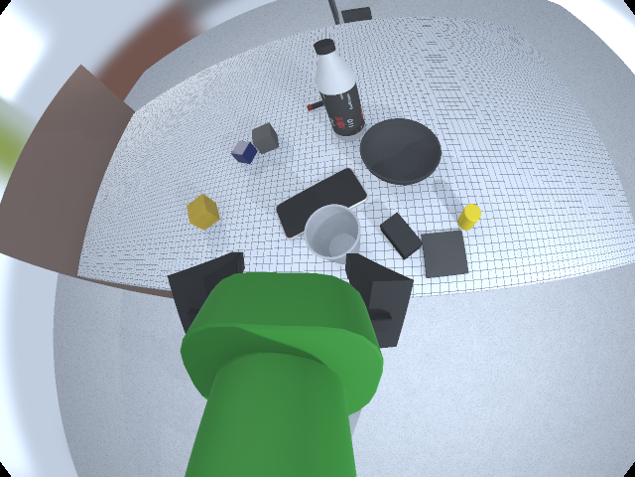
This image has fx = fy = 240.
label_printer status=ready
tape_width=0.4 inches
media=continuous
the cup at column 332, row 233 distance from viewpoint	14.7 inches
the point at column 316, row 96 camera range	20.1 inches
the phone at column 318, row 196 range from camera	16.2 inches
